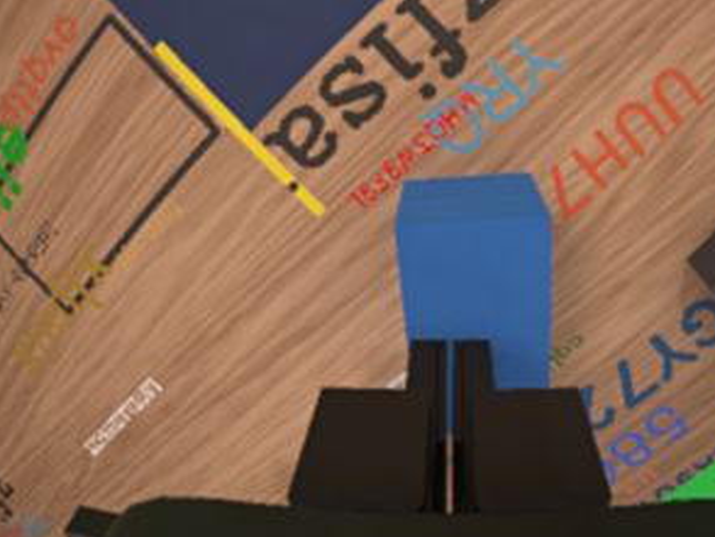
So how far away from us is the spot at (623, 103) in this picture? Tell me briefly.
It's about 12.9 cm away.
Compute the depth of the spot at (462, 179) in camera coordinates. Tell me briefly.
It's 14 cm away.
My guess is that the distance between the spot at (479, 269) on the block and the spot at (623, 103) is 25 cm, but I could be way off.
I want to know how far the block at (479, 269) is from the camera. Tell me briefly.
Its depth is about 11.9 cm.
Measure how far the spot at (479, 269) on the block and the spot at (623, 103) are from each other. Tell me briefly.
About 5.5 cm apart.
